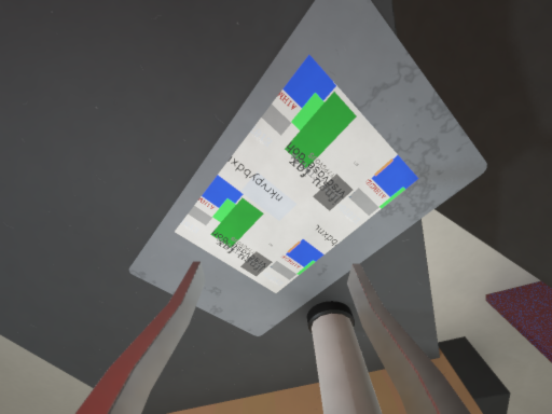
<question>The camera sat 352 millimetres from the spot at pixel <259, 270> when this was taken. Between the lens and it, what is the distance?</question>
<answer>The depth is 352 millimetres.</answer>
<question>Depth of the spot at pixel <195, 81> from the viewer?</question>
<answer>227 millimetres from the camera.</answer>
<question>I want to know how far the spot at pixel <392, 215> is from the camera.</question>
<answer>302 millimetres from the camera.</answer>
